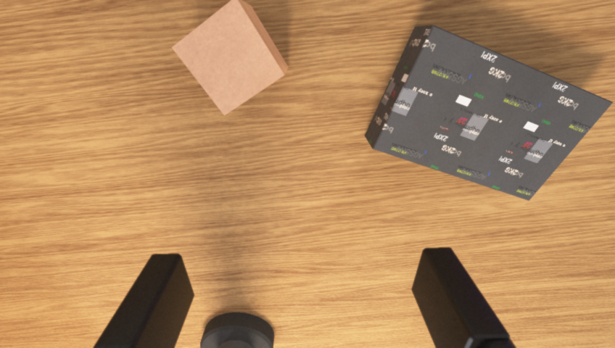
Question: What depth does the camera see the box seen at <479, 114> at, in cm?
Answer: 18.6 centimetres

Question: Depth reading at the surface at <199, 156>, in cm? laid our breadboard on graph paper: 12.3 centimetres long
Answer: 23.3 centimetres

